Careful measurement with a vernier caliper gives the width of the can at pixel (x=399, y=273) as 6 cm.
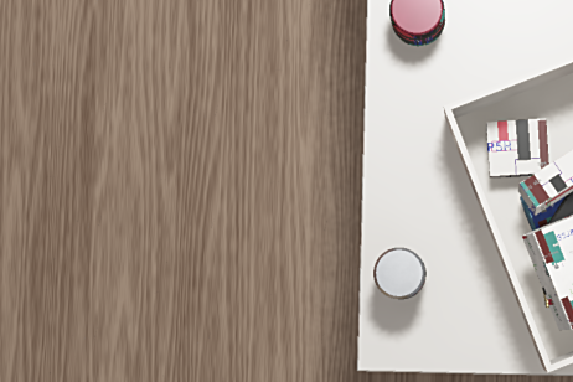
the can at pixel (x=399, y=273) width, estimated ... 6 cm
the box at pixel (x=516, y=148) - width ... 7 cm
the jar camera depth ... 239 cm
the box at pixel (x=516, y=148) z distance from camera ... 243 cm
